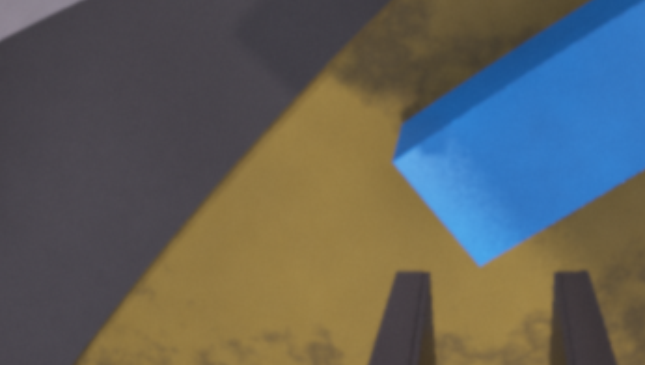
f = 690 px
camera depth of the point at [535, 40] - 8 inches
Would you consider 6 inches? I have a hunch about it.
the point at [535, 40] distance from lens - 8 inches
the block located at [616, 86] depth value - 7 inches
